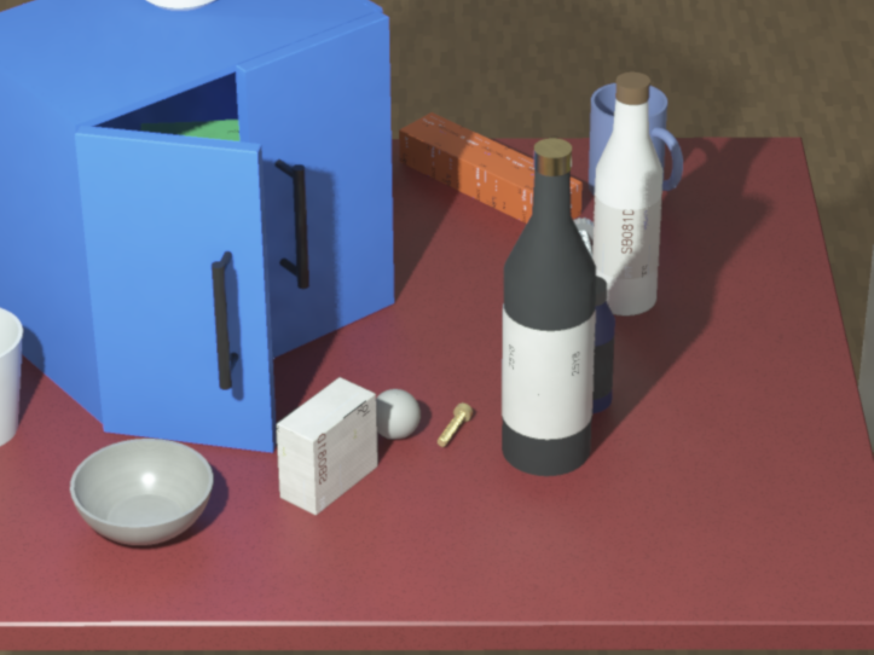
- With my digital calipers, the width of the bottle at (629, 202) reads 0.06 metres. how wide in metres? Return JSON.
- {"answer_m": 0.06}
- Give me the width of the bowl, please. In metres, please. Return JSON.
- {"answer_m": 0.12}
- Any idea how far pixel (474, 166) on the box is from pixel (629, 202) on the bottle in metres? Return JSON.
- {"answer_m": 0.27}
